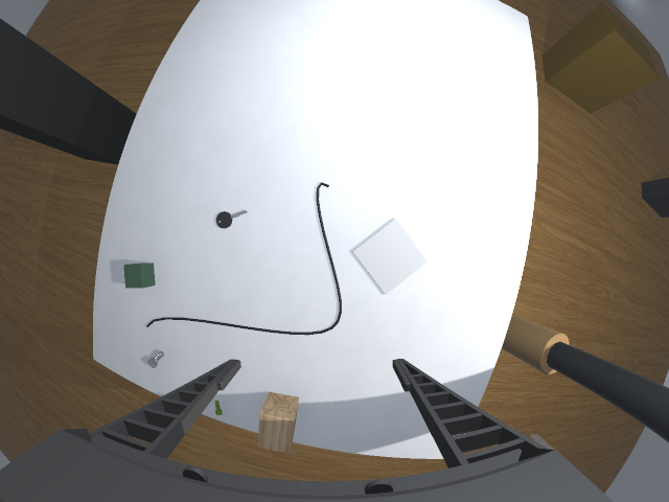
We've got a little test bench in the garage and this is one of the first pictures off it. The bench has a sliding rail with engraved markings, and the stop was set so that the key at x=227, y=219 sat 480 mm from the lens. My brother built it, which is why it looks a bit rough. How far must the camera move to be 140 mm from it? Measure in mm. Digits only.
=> 340
